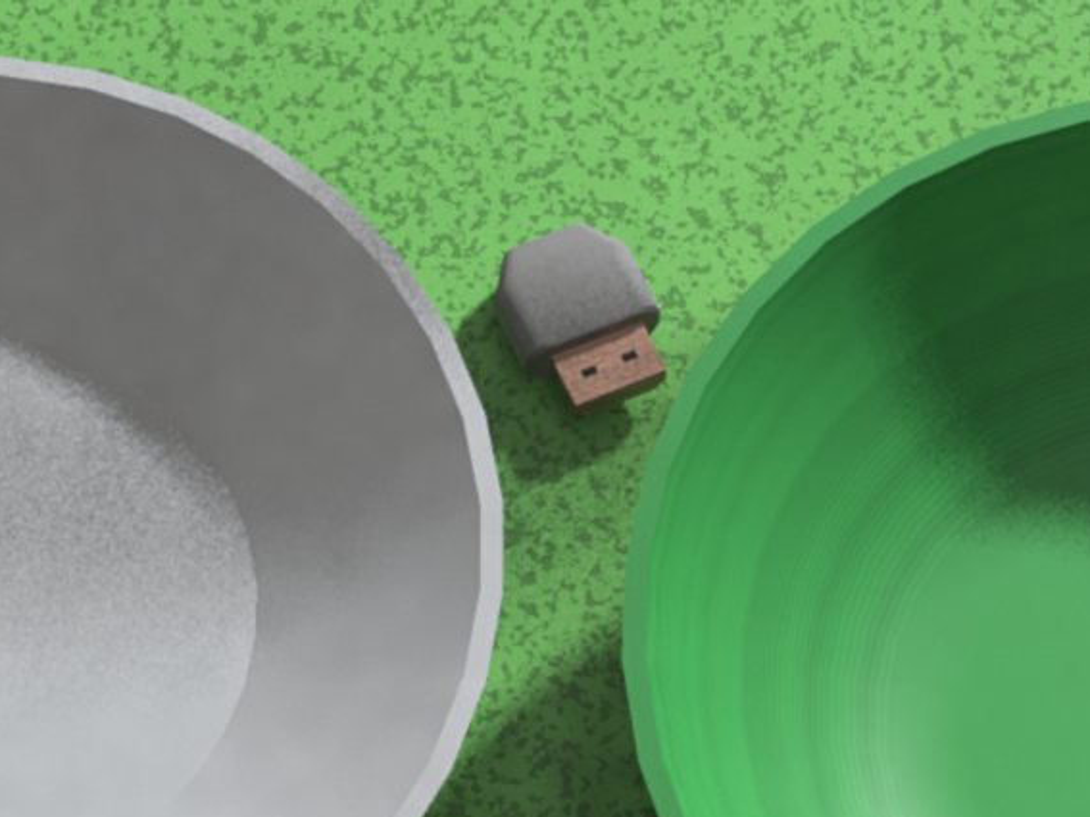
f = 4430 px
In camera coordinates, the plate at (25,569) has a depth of 61.2 cm.
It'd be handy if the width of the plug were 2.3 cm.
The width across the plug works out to 2.1 cm.
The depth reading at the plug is 62.3 cm.
